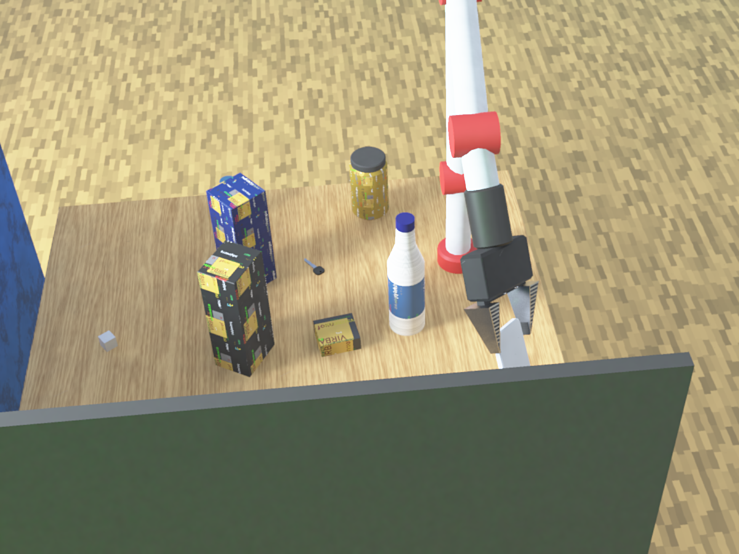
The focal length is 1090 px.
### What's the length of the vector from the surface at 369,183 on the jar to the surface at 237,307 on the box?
Around 1.4 feet

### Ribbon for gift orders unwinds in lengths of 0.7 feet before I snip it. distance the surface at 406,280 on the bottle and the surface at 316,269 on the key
Around 0.9 feet

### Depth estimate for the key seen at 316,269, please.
Around 6.4 feet

